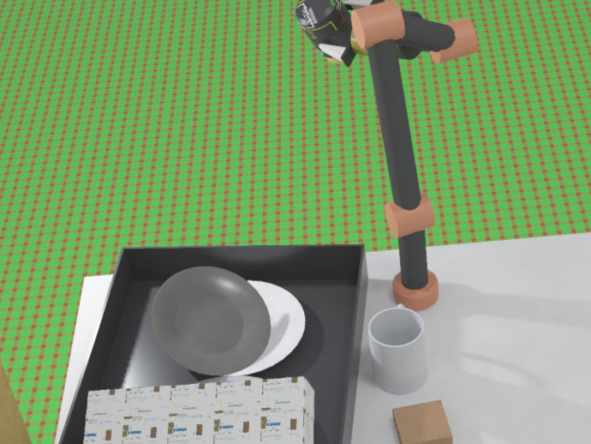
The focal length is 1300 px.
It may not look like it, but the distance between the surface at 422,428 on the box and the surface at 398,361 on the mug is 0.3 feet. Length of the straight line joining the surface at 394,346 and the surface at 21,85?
7.2 feet
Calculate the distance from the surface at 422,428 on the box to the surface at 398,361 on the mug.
0.3 feet
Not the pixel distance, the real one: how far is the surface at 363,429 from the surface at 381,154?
5.1 feet
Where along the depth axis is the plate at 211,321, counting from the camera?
5.9 feet
